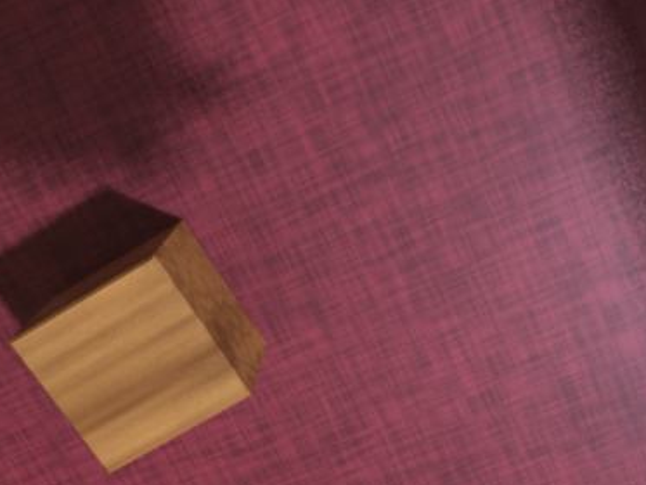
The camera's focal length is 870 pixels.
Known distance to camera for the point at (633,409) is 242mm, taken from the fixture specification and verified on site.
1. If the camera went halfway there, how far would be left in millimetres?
121mm
